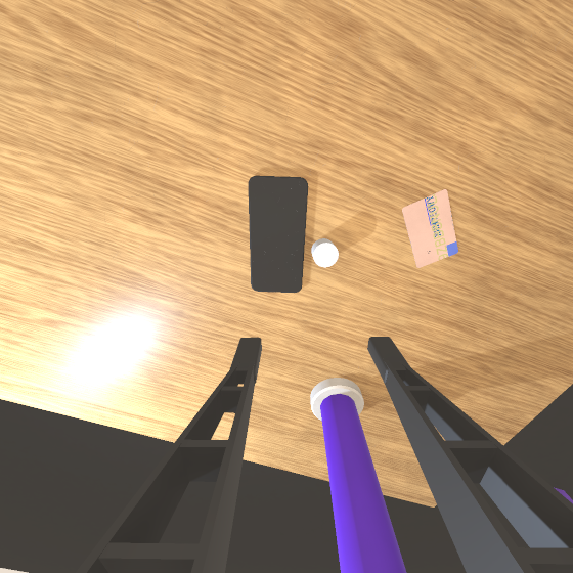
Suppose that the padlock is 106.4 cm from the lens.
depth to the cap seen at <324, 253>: 28 cm
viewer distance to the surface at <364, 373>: 38.5 cm
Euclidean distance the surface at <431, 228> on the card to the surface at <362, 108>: 16.2 cm
